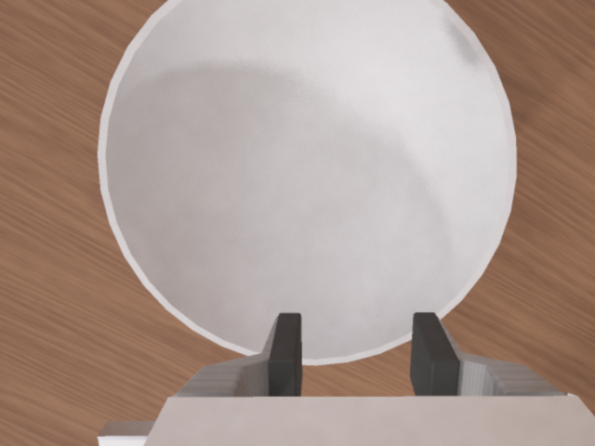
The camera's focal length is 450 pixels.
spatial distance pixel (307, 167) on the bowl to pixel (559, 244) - 13.7 cm
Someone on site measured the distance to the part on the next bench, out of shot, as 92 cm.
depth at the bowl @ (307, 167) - 22.2 cm
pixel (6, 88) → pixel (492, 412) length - 24.8 cm
